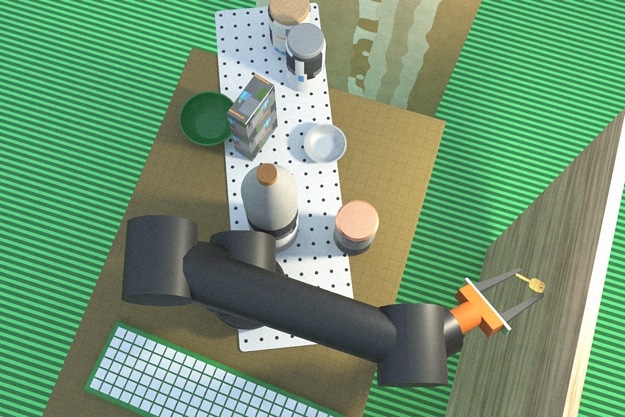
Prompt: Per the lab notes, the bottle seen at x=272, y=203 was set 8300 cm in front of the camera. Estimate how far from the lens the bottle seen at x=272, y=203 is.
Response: I think there's been a mix-up: it looks like 112.1 cm, not 8300 cm.

